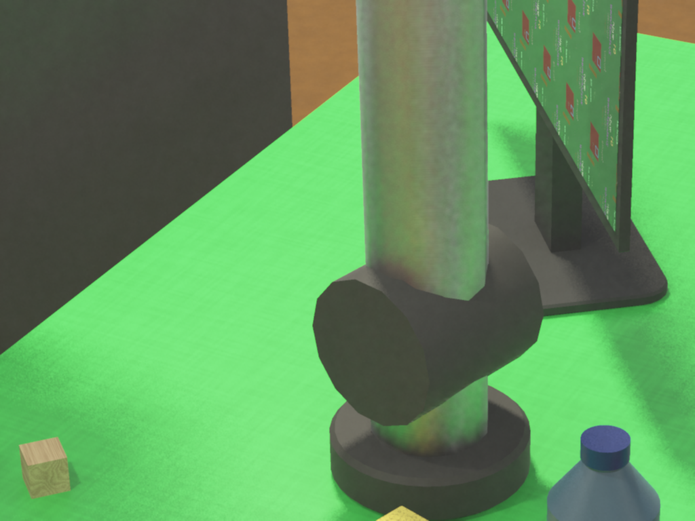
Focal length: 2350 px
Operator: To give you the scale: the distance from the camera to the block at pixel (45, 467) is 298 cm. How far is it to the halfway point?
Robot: 149 cm
